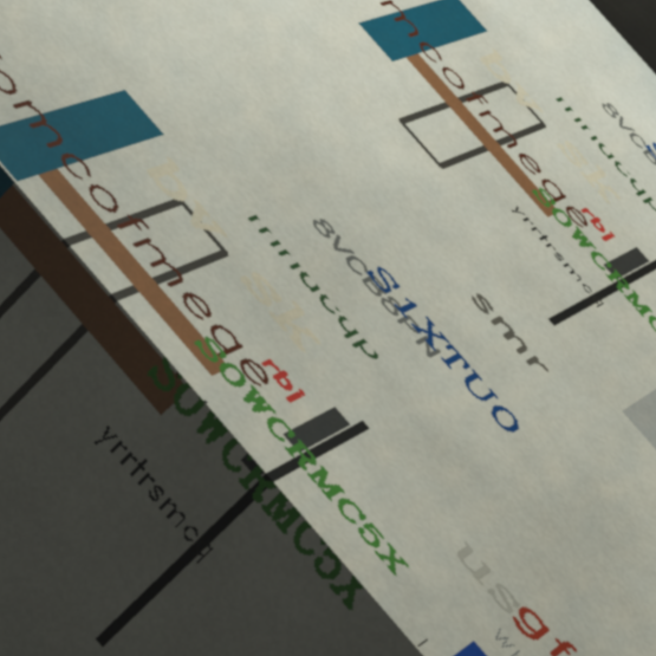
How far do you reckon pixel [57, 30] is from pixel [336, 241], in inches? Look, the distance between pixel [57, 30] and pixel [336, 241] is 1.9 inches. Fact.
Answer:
1.9 inches
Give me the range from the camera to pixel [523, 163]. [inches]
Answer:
21.9 inches
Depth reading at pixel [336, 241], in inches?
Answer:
19.3 inches
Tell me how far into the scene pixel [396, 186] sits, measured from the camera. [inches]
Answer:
20.3 inches
